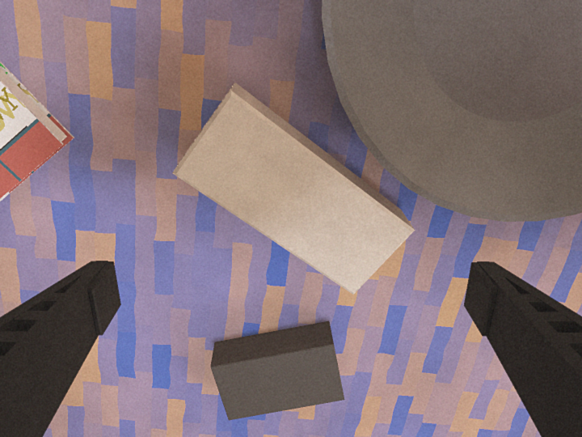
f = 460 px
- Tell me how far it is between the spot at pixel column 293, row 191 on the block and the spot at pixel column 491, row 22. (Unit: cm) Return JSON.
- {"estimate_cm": 9.9}
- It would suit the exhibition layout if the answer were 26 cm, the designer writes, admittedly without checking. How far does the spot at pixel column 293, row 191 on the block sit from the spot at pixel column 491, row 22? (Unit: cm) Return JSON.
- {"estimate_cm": 9.9}
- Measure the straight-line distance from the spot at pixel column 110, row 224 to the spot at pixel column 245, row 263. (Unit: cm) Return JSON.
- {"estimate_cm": 6.3}
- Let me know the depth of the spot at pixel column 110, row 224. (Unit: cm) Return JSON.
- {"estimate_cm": 20.7}
